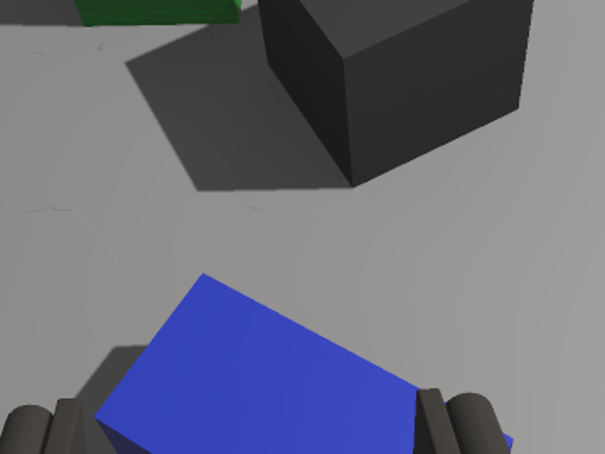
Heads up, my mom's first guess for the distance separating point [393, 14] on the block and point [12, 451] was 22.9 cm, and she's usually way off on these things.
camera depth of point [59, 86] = 27 cm
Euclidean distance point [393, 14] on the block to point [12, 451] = 14 cm
